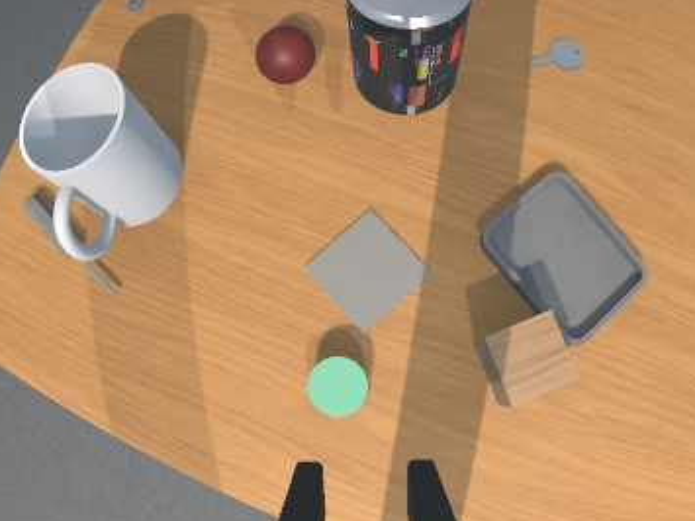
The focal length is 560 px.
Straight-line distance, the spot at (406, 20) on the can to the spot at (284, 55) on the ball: 11 centimeters.
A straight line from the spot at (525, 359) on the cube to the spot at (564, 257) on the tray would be 9 centimeters long.
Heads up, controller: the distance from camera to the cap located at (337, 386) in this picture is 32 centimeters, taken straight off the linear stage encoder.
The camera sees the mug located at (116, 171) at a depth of 30 centimeters.
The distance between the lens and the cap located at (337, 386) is 32 centimeters.
